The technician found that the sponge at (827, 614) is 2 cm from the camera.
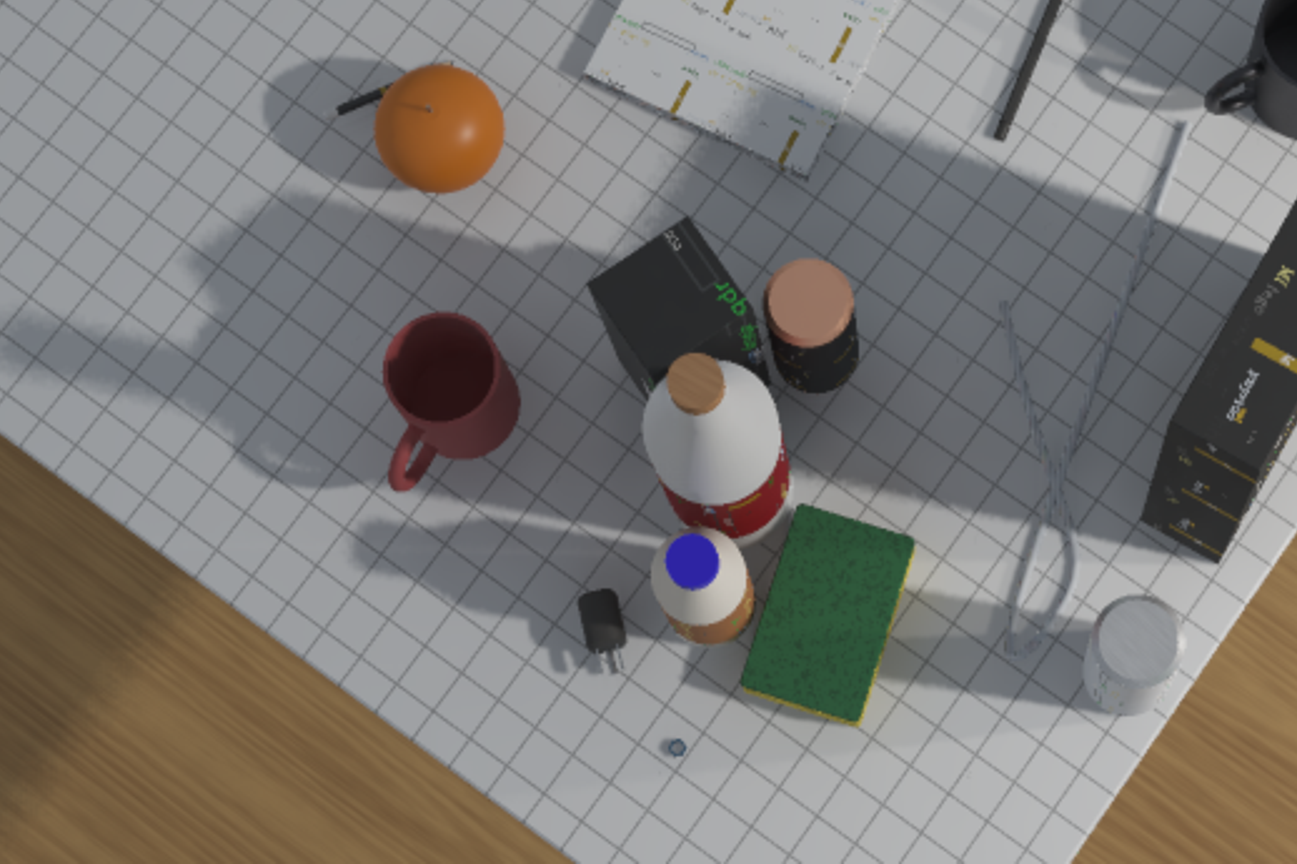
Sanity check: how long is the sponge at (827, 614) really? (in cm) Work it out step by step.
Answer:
2 cm can't be right, so I'll go by the picture.
Distance ≈ 199.0 cm
Edge pixels: (799, 707), (857, 523)
Apparent size = √((857 − 799)² + (707 − 523)²) = 193 px
Focal length ≈ 3340 px
True size = distance × apparent size / focal length = 199.0 × 193 / 3340 = 11.5 cm
